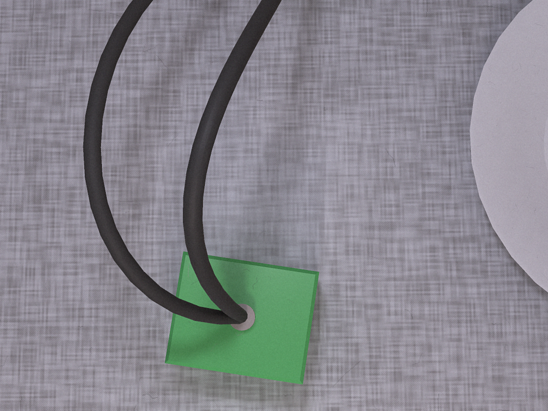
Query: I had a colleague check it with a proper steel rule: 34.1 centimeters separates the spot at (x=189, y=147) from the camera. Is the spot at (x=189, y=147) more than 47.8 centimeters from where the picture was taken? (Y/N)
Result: N
